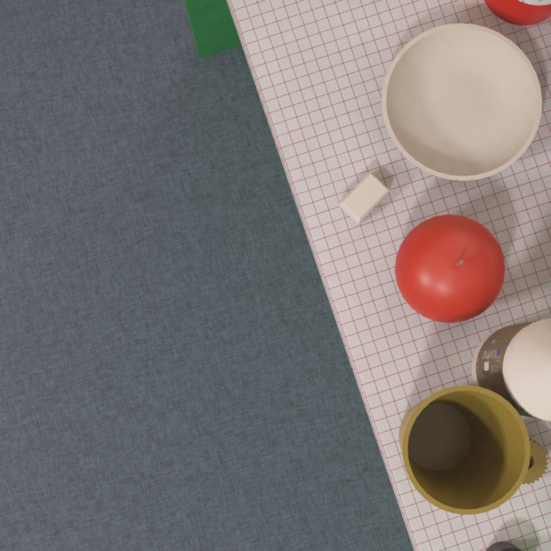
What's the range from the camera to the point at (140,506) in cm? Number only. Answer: 153.3
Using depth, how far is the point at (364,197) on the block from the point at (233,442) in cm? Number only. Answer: 92.9
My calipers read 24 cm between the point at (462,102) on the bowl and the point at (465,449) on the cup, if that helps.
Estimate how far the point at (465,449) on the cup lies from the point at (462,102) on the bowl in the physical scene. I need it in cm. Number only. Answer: 24
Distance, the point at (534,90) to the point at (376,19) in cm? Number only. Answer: 12.3
